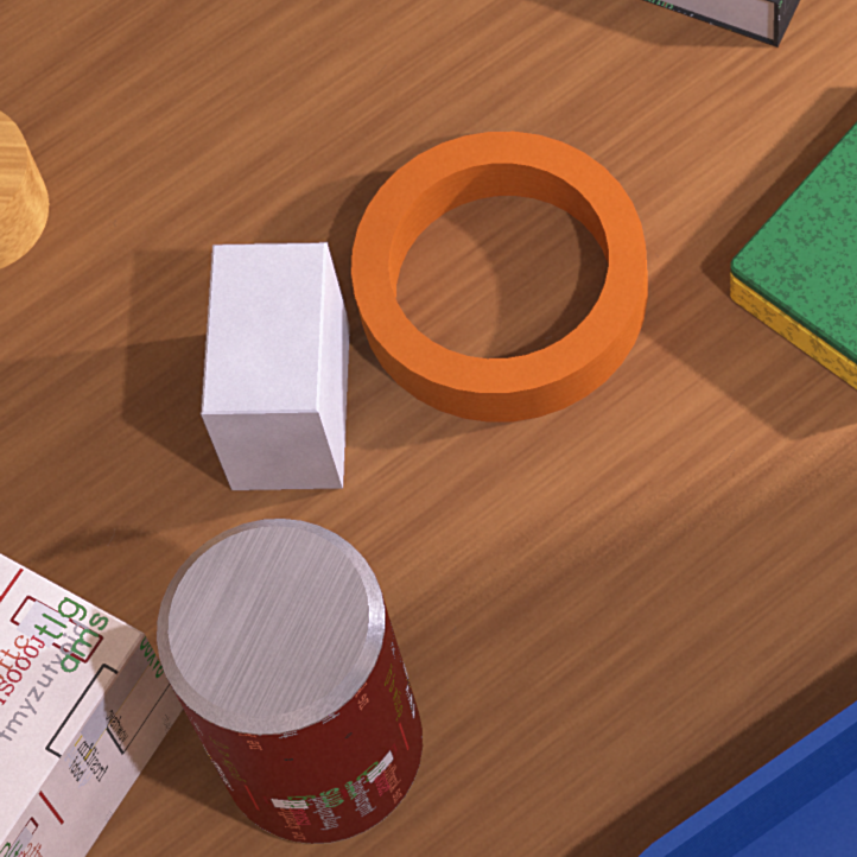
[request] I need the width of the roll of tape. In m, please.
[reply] Just about 0.1 m.
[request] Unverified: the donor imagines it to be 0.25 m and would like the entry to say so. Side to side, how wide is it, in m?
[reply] I'd estimate 0.1 m.
